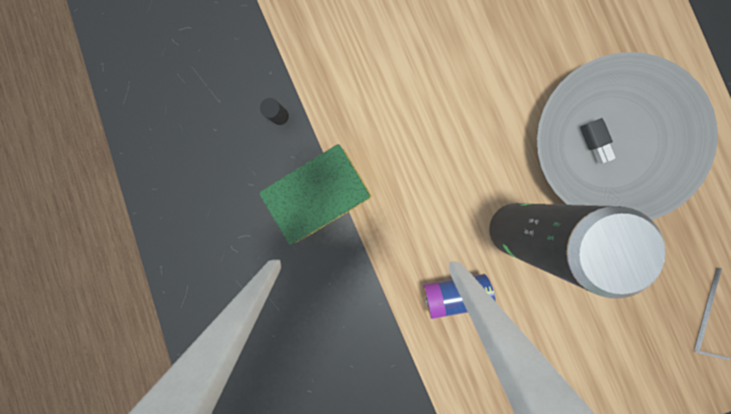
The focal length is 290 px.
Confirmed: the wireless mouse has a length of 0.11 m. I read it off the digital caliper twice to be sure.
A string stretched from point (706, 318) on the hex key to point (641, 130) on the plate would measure 0.194 m.
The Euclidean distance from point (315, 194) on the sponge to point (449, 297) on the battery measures 0.157 m.
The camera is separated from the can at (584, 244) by 0.162 m.
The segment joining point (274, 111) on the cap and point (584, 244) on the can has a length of 0.266 m.
